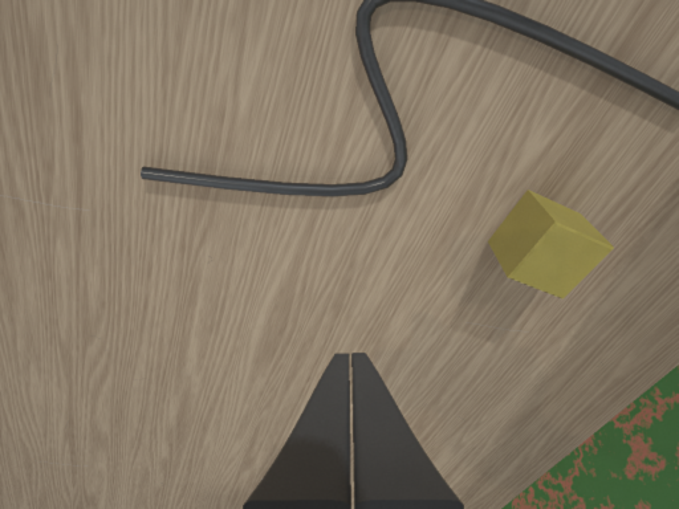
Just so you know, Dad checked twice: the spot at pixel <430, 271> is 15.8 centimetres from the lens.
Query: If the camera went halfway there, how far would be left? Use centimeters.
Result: 7.9cm
